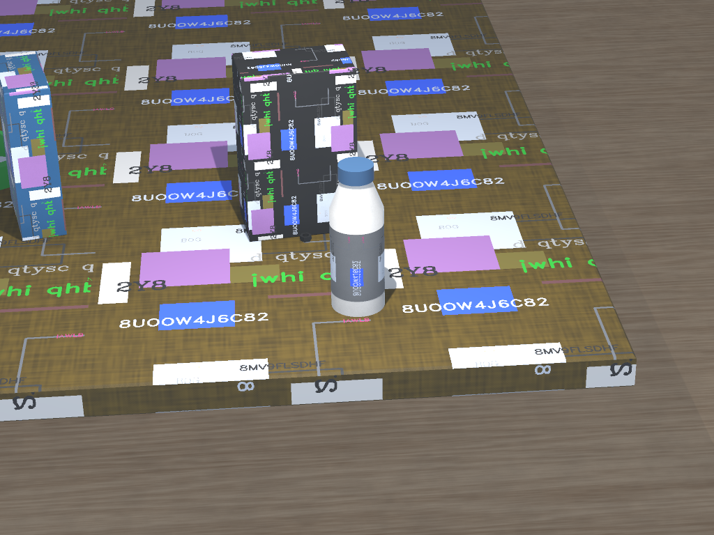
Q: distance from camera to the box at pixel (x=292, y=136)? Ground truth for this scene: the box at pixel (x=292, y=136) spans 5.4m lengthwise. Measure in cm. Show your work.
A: 5.4m can't be right, so I'll go by the picture.
Real size ≈ 17.1 cm
Edges: (292, 48), (303, 232)
Size in the image = √((303 - 292)² + (232 - 48)²) = 184 px
Focal length ≈ 1620 px
Distance = focal length × real size / size in the image = 1620 × 17.1 / 184 = 150.6 cm
